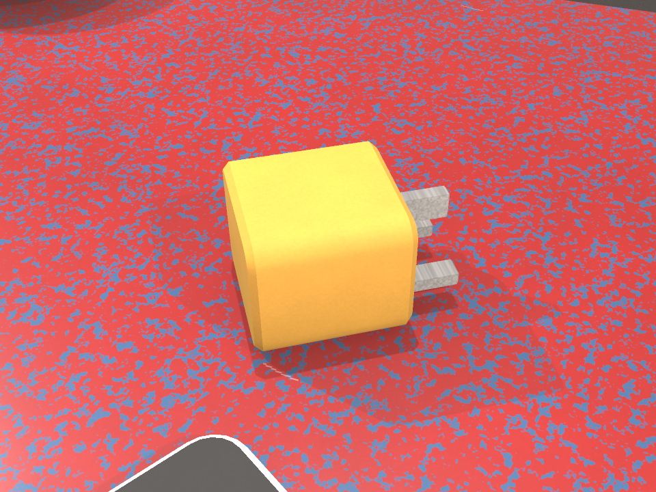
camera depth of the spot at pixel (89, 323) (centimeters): 24
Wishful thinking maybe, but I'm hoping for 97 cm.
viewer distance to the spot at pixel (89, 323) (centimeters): 24
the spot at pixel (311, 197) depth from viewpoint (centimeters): 22
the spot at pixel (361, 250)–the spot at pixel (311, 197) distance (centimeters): 2
